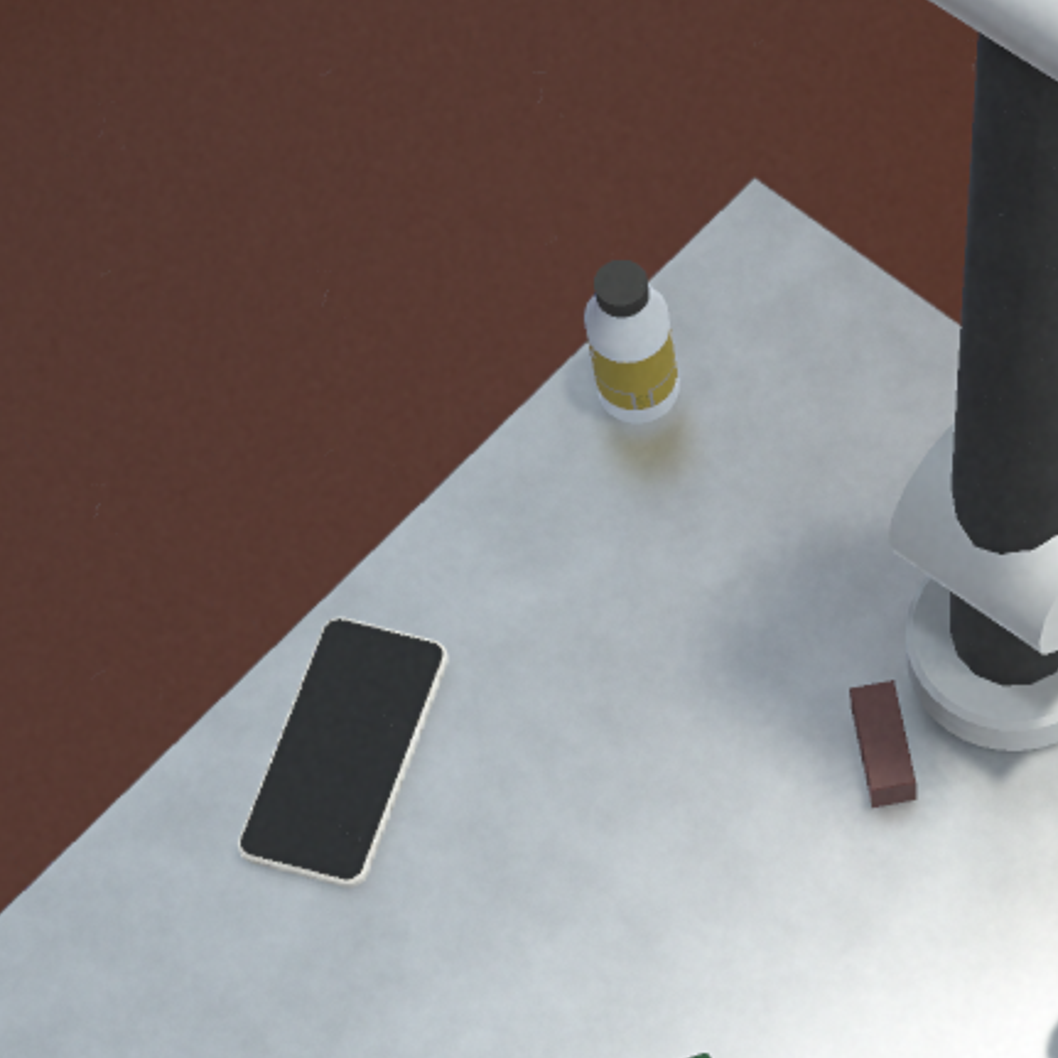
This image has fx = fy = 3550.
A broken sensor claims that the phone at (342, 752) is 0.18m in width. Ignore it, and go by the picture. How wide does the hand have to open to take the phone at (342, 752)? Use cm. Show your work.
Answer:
Depth ≈ 196.9 cm
Edge pixels: (282, 729), (404, 775)
Apparent size = sqrt((404 - 282)^2 + (775 - 729)^2) = 130 px
True size = depth * apparent size / focal length = 196.9 * 130 / 3550 = 7.2 cm
